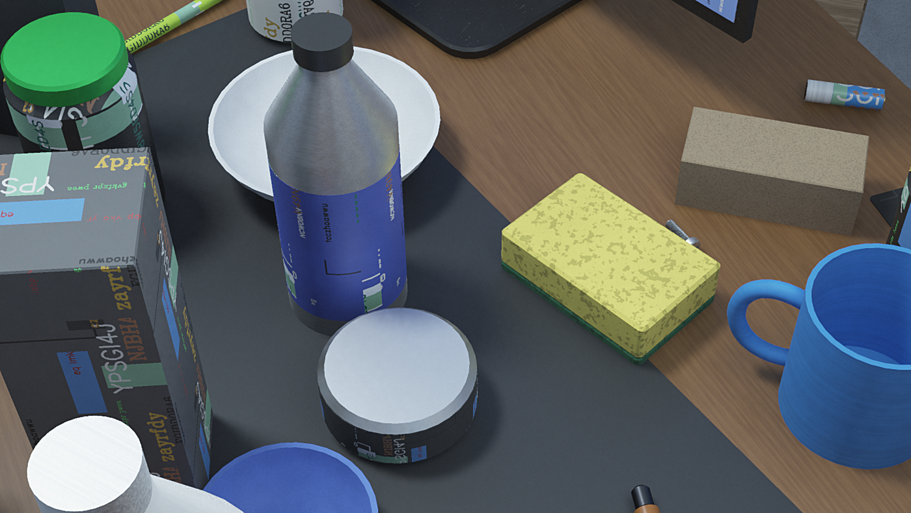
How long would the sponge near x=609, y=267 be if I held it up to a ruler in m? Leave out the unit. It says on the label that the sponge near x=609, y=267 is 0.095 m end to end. 0.095
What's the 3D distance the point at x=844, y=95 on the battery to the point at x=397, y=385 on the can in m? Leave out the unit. 0.324
